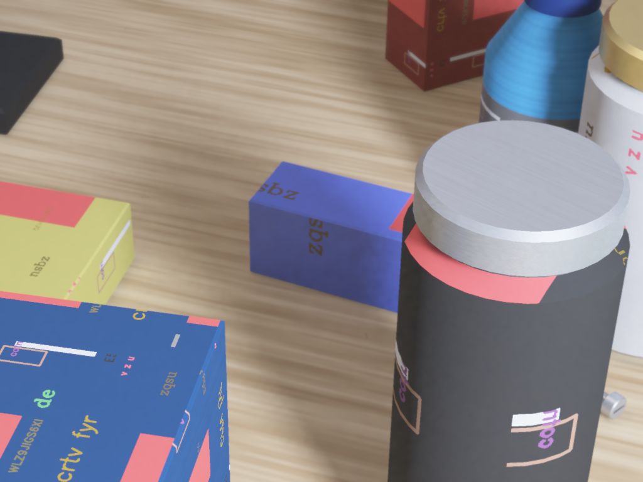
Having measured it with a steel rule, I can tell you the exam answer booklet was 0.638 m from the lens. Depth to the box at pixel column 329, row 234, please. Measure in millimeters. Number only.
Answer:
558
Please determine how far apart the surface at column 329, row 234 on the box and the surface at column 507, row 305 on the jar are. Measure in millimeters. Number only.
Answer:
193
